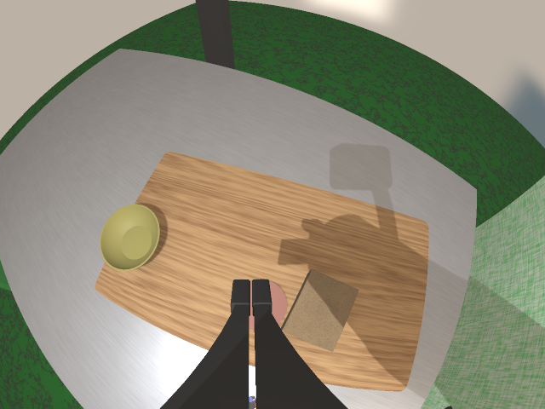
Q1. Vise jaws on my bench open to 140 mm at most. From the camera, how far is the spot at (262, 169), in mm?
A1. 482 mm

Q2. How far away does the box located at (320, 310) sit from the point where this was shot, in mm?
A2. 321 mm

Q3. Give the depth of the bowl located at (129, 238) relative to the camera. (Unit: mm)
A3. 392 mm

